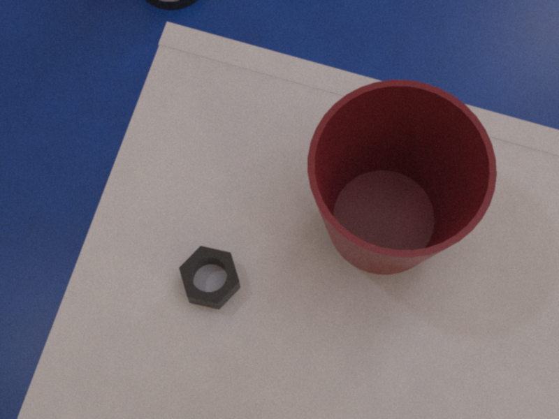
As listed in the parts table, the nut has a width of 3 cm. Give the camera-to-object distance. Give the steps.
Real span = 3.0 cm (your figure)
Edge pixels: (184, 285), (235, 270)
Apparent span = sqrt((235 - 184)^2 + (285 - 270)^2) = 53 px
Focal length: about 980 px
Depth = focal length * real span / apparent span = 980 * 3.0 / 53 = 55.5 cm
